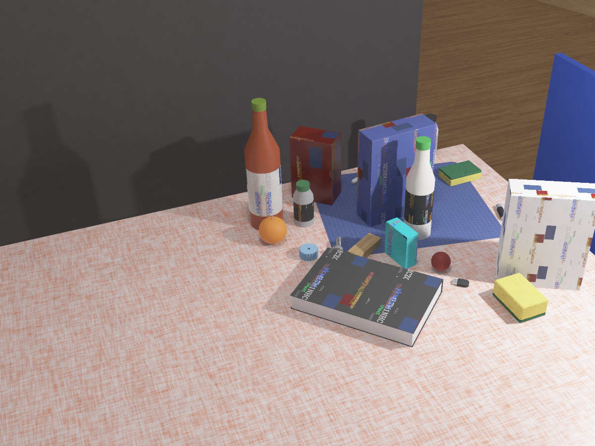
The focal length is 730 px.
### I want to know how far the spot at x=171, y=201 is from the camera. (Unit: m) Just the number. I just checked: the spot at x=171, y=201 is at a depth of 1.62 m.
1.62

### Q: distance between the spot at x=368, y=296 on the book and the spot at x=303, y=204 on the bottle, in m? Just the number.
0.24

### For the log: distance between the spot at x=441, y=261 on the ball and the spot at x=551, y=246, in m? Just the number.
0.17

